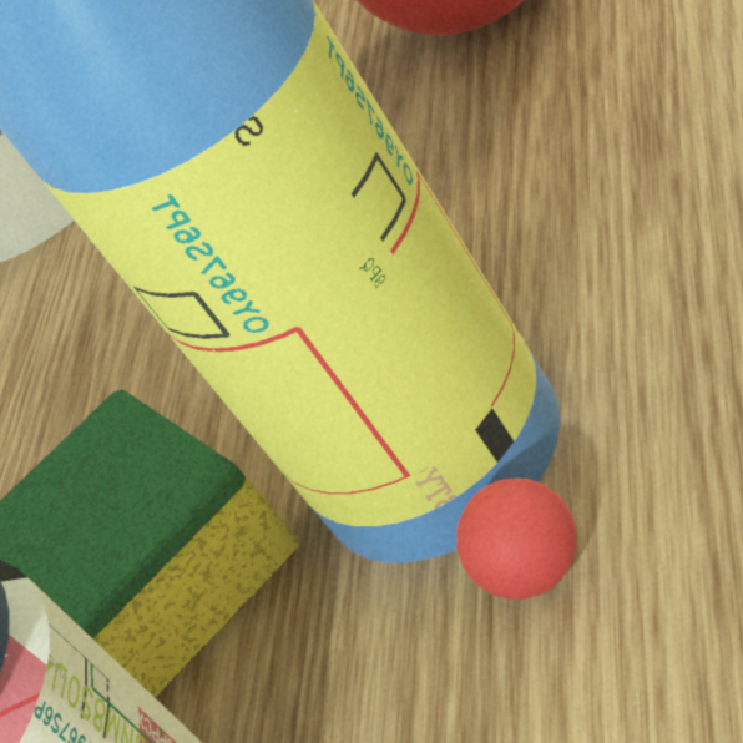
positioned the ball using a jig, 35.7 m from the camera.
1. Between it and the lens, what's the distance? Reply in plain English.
Roughly 35.7 centimeters. The 35.7 m figure must have the wrong number or unit.
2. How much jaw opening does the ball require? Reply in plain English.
Probably around 2.6 centimeters.
